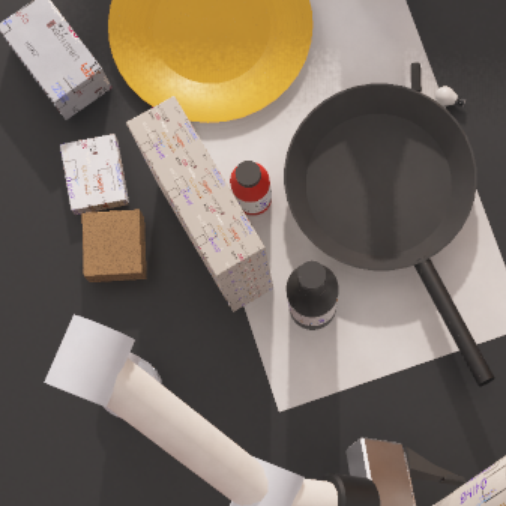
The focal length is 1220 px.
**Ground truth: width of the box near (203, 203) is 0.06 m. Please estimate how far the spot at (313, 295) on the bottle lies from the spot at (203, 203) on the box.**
0.16 m

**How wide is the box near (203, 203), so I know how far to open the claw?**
0.06 m

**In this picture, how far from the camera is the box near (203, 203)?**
1.29 m

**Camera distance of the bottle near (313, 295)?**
1.35 m

